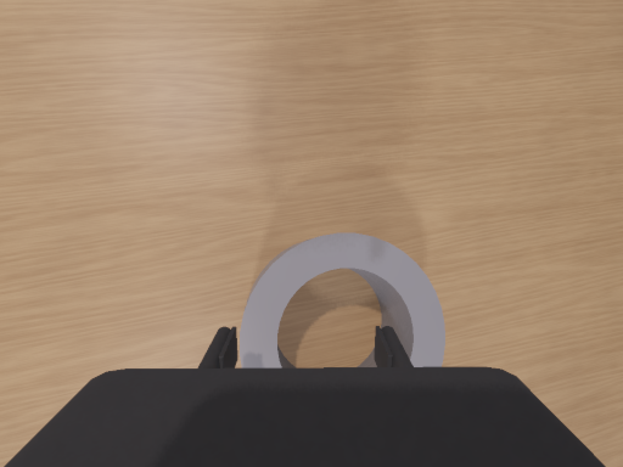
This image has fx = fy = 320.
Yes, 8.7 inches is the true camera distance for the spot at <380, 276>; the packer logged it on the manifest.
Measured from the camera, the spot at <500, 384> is 3.2 inches away.
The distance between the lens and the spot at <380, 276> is 8.7 inches.
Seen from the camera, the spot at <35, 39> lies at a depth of 9.9 inches.
